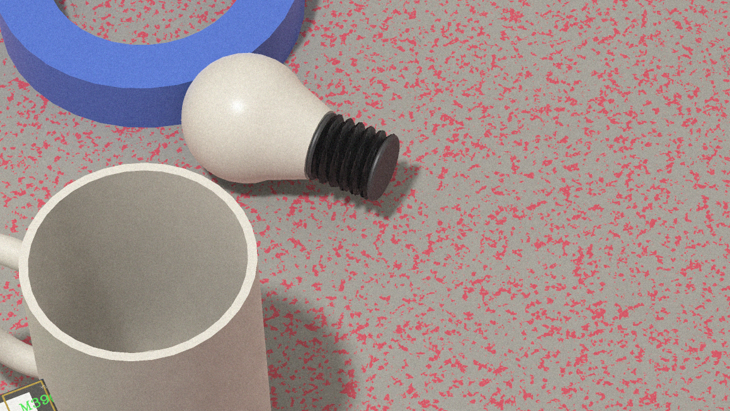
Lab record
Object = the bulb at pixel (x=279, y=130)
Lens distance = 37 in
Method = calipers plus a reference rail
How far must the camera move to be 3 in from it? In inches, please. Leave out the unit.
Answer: 34
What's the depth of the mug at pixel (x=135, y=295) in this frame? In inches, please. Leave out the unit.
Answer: 35.7
